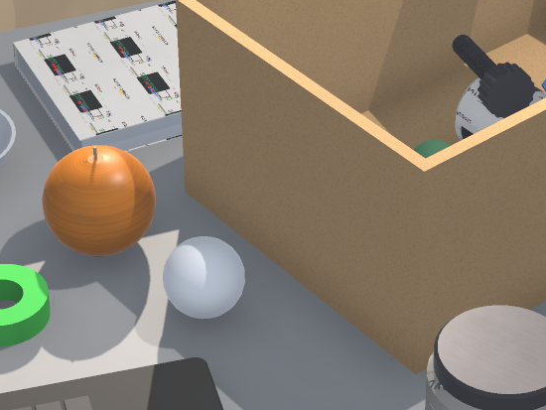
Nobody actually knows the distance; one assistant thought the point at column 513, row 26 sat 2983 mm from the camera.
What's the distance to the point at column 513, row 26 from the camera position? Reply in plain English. Maybe 1659 mm.
